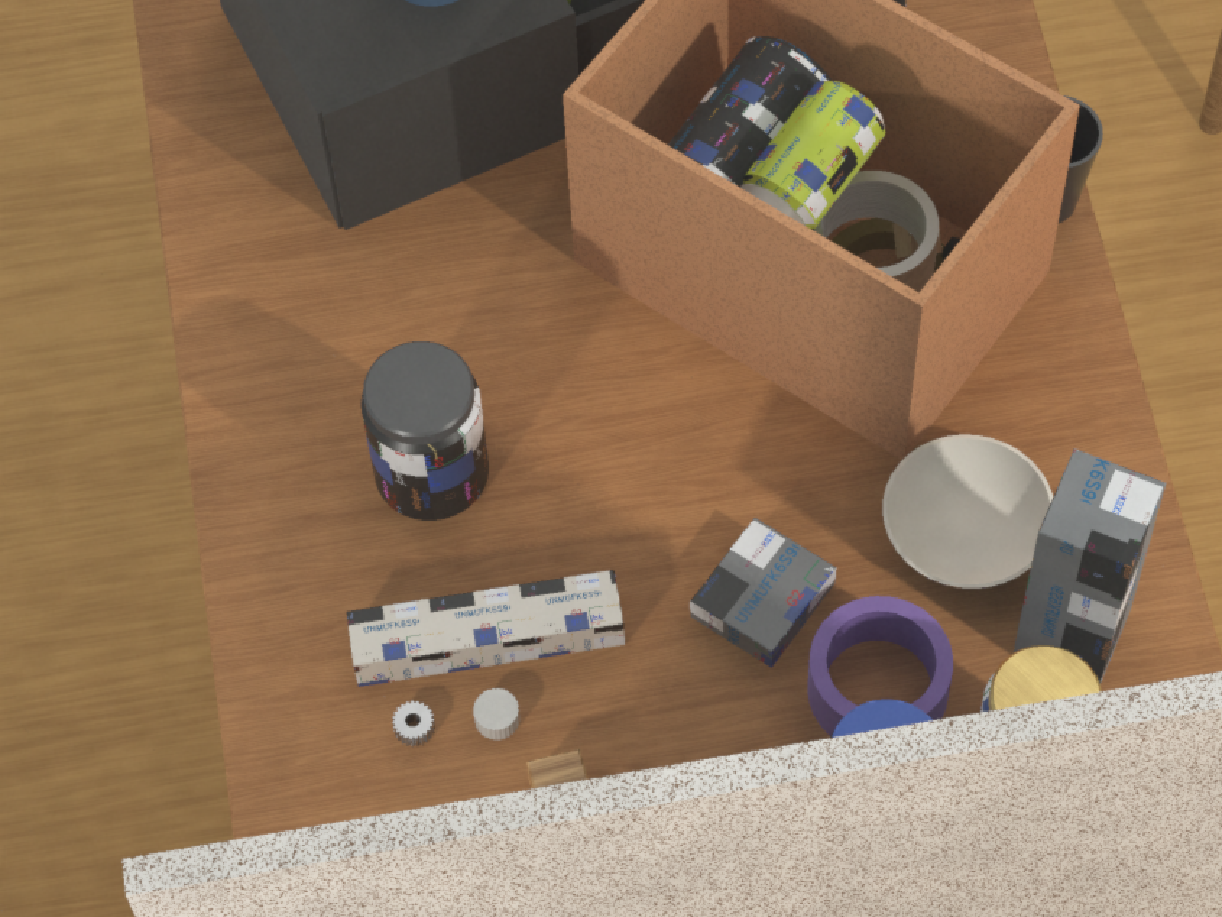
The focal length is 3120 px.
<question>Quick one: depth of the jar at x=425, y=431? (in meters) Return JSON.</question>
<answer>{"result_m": 2.16}</answer>
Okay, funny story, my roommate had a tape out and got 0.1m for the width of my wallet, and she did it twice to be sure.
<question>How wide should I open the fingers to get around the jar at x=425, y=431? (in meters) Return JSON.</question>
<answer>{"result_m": 0.08}</answer>
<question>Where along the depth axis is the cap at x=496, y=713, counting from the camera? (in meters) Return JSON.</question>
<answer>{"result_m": 2.18}</answer>
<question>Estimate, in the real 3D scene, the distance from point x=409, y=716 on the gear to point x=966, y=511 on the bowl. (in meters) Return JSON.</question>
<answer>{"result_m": 0.43}</answer>
